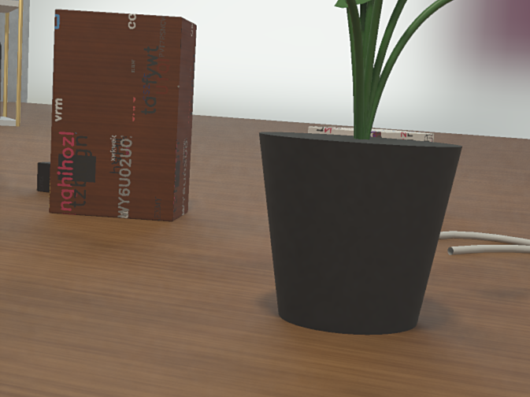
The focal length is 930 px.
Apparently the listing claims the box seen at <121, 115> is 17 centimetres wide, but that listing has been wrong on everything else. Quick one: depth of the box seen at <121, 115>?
73.6 centimetres

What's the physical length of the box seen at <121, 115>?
16.1 centimetres

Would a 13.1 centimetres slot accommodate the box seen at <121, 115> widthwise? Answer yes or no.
yes

